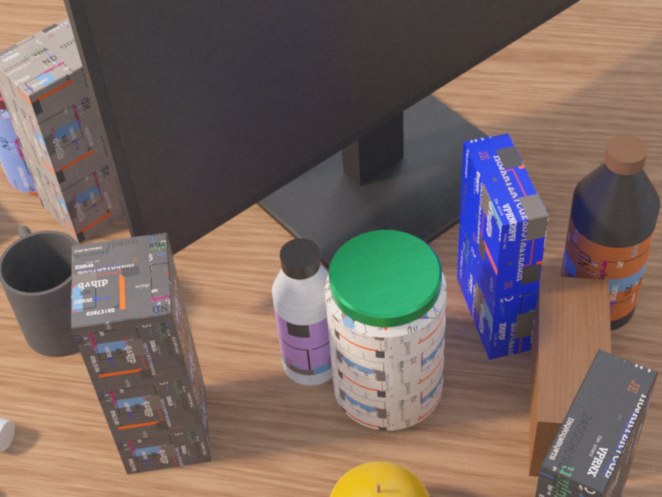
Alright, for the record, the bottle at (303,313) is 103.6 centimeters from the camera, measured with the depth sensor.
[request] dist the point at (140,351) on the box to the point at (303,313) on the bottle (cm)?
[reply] 16.9 centimeters
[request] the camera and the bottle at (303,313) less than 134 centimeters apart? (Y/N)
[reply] Y
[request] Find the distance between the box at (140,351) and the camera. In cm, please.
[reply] 93.1 centimeters
